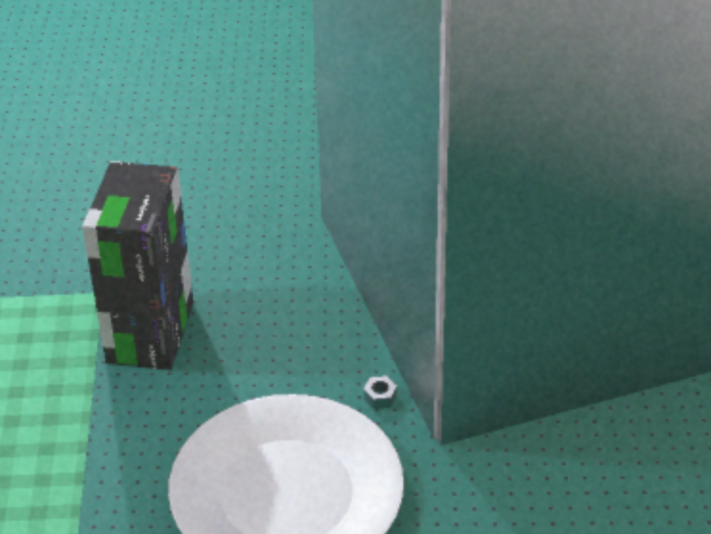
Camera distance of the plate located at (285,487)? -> 1313 millimetres.
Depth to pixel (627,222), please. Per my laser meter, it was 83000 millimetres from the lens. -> 83000 millimetres can't be right. It looks like about 1246 millimetres.
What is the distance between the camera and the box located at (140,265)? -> 1334 millimetres.
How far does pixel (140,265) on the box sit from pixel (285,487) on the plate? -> 227 millimetres.
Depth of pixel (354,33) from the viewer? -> 1287 millimetres.
